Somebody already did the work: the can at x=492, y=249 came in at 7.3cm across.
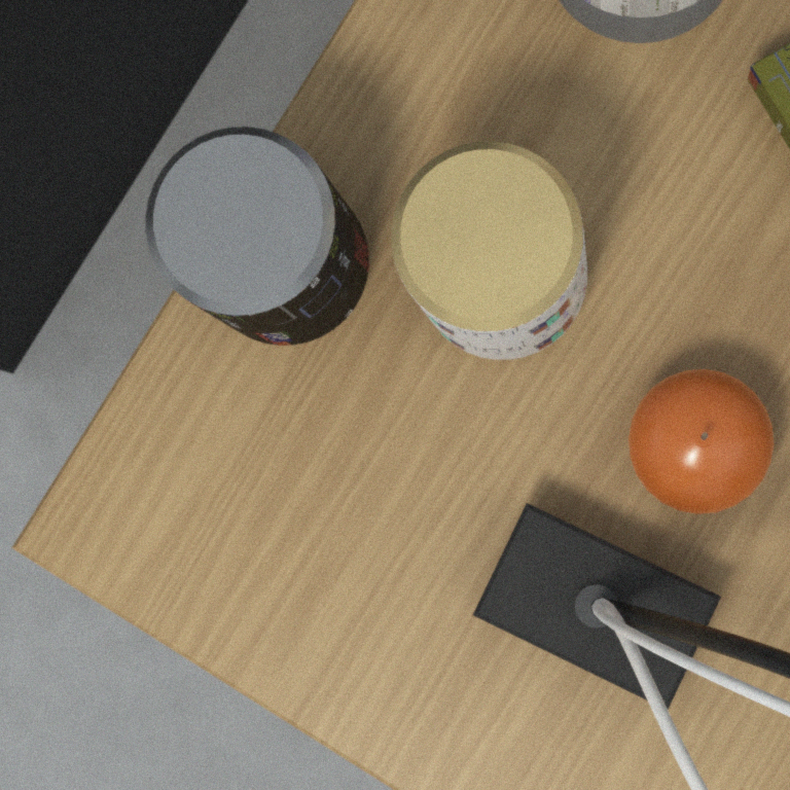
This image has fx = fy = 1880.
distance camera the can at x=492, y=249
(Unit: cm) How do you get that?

Actual size = 7.3 cm (your figure)
Edge pixels: (394, 260), (583, 241)
Apparent size = sqrt((583 - 394)**2 + (260 - 241)**2) = 190 px
Depth = focal length * actual size / apparent size = 1880 * 7.3 / 190 = 72.2 cm
